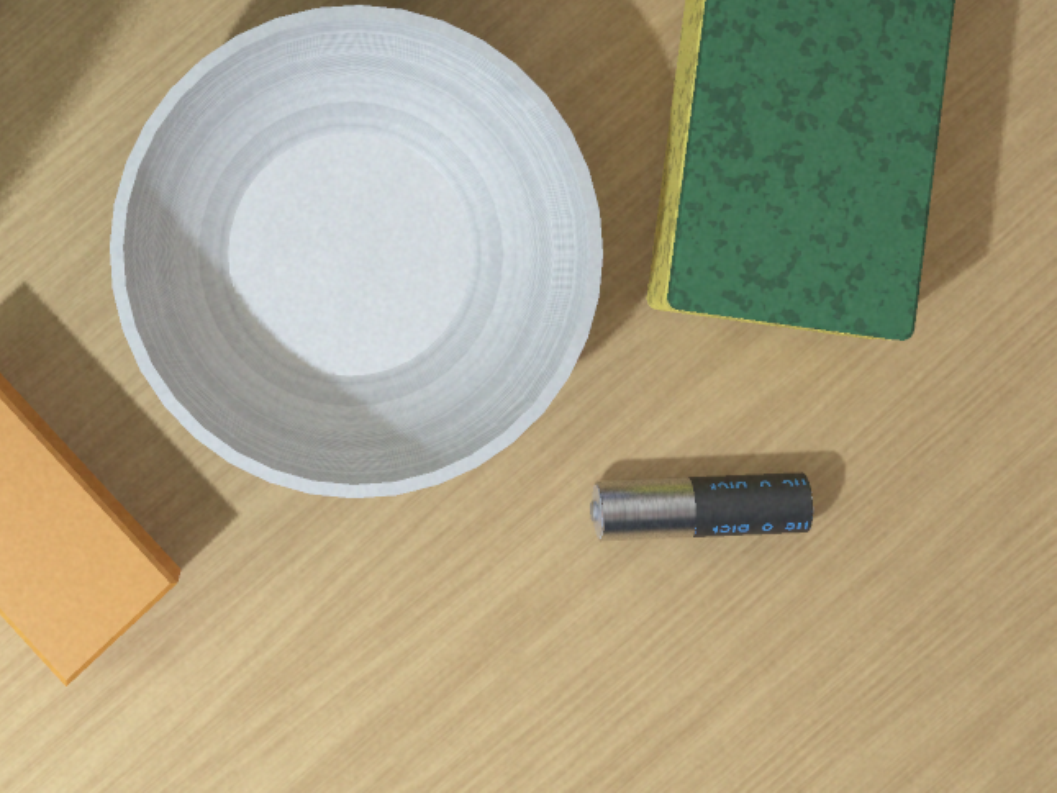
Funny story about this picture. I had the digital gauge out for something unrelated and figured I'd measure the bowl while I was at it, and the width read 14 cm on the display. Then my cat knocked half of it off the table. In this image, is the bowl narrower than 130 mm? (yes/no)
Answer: No
